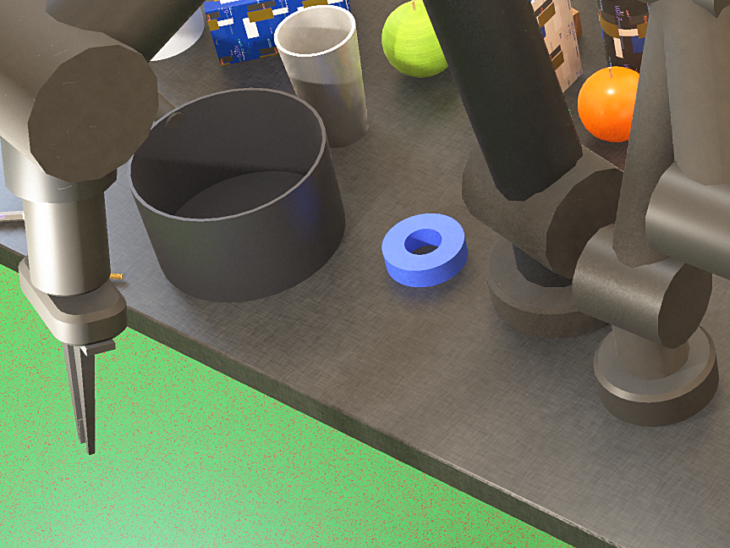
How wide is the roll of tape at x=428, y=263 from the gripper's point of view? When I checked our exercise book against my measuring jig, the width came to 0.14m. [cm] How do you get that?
Depth ≈ 199.5 cm
Endpoints: (385, 260), (465, 240)
Apparent size = √((465 - 385)² + (260 - 240)²) = 82 px
Focal length ≈ 2400 px
Physical size = depth · apparent size / focal length = 199.5 · 82 / 2400 = 6.8 cm
